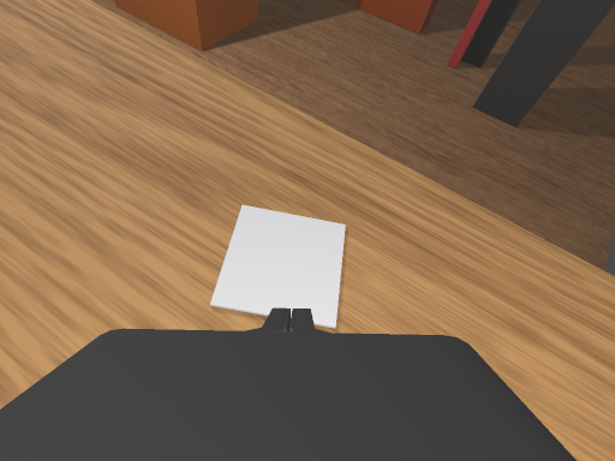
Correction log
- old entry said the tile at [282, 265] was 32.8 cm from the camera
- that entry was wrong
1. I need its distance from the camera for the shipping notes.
roughly 25.3 cm
